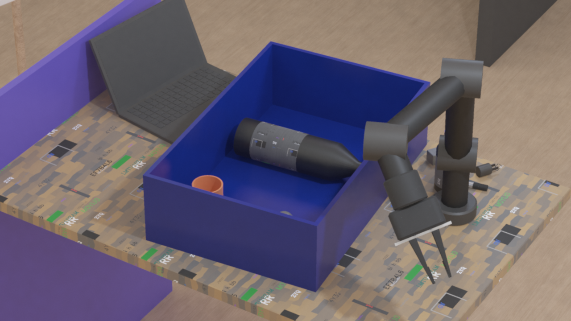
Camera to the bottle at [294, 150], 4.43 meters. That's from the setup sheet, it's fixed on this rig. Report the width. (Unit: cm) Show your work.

Distance ~ 443.0 cm, as given
Edge pixels: (292, 170), (302, 133)
Apparent size = sqrt((302 - 292)**2 + (170 - 133)**2) = 38 px
Focal length ~ 1840 px
Actual size = distance * apparent size / focal length = 443.0 * 38 / 1840 = 9.1 cm
